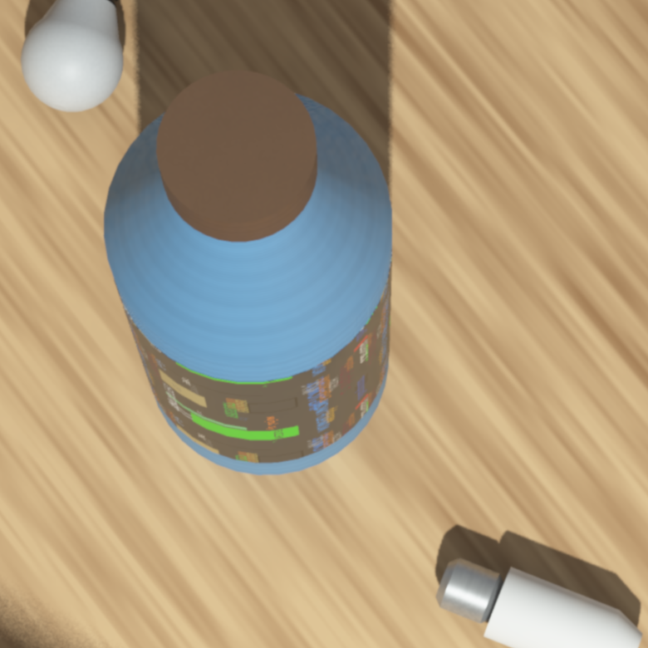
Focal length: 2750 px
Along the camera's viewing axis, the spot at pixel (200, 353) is 56 cm out.
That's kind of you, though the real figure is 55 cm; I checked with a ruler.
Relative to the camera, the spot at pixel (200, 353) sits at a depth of 55 cm.
